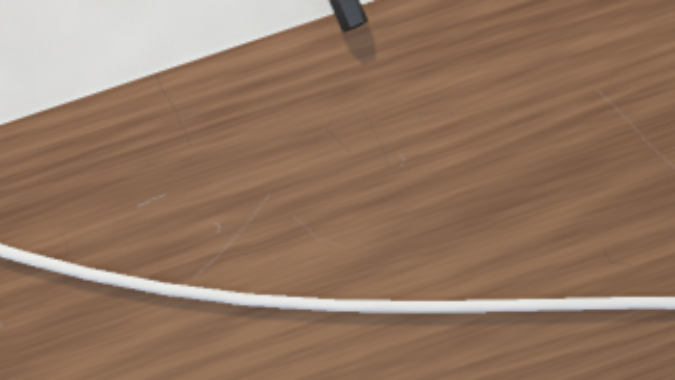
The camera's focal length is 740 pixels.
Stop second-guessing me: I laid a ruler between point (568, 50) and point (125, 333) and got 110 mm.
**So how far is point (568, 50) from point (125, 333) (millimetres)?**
110 mm.

